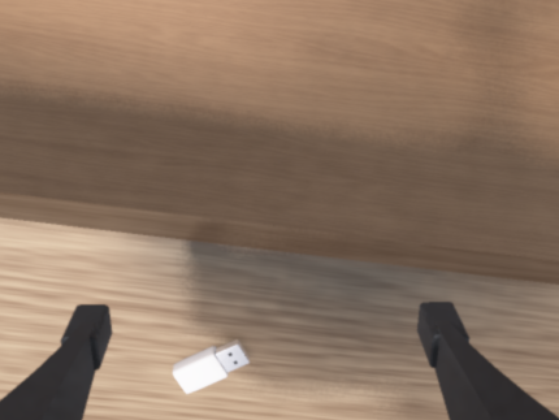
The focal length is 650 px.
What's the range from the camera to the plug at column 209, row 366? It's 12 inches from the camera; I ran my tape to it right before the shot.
The distance between the lens and the plug at column 209, row 366 is 12 inches.

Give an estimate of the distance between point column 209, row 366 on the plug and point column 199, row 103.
In the real scene, point column 209, row 366 on the plug and point column 199, row 103 are separated by 30.2 inches, point to point.

